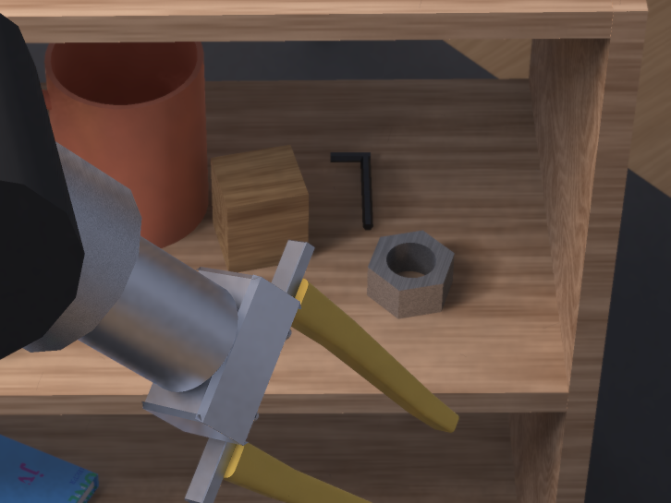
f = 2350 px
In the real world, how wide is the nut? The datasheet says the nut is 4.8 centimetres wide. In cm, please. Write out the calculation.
Real span = 4.8 cm (given)
No estimate is needed, so the answer is 4.8 cm.
